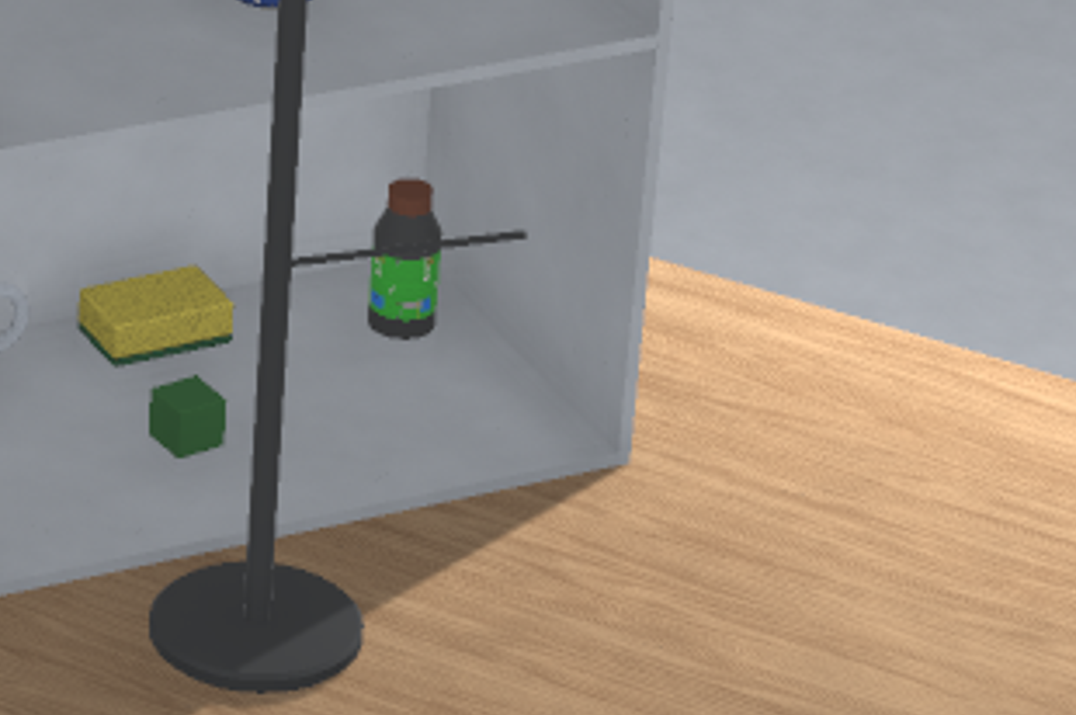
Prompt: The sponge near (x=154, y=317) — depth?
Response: 3.47m

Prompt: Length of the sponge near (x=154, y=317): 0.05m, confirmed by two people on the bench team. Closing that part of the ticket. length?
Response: 0.05m

